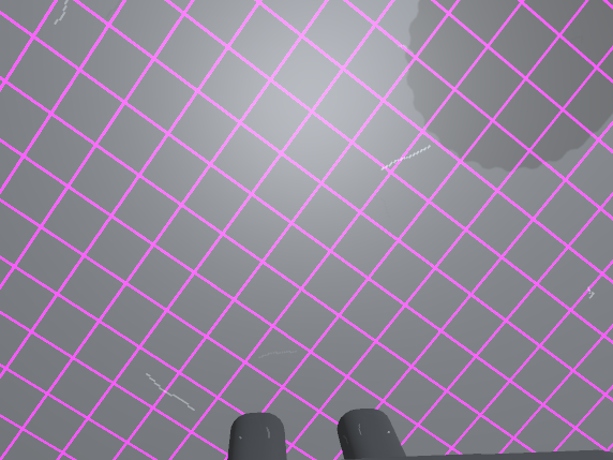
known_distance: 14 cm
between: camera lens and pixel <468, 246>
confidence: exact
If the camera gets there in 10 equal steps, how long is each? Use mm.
14 millimeters
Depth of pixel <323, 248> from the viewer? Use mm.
~135 millimeters
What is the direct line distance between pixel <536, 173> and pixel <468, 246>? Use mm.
~27 millimeters
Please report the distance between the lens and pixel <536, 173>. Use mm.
~138 millimeters
